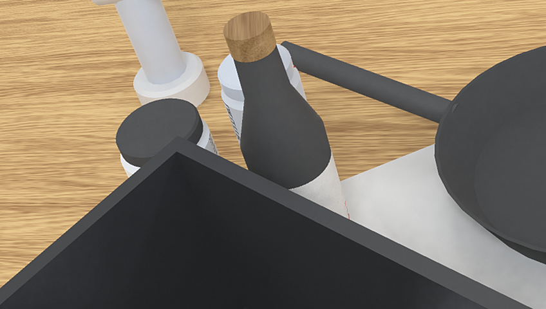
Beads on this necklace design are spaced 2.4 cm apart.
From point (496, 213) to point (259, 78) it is 24.3 cm.
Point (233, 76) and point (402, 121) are 21.2 cm apart.
